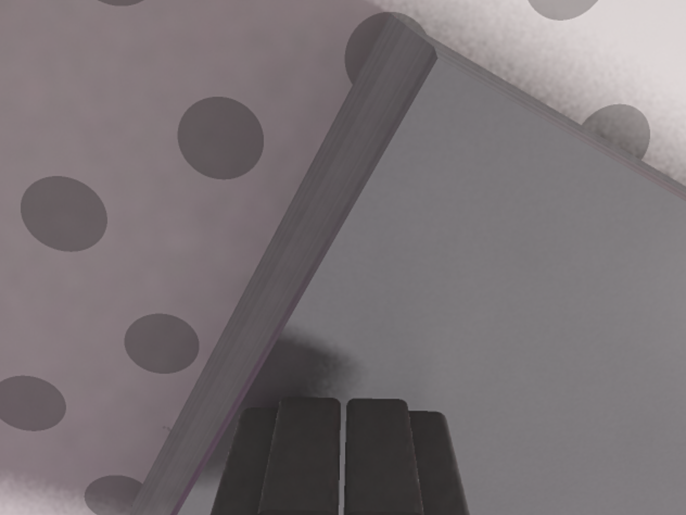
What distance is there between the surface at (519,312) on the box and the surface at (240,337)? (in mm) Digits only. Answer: 47
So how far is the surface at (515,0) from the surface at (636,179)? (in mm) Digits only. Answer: 41
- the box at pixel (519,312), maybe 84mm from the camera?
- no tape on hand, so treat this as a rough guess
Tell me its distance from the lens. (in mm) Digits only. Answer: 86
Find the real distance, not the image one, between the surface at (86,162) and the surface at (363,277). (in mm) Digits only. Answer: 57
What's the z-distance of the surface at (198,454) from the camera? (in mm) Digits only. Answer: 98
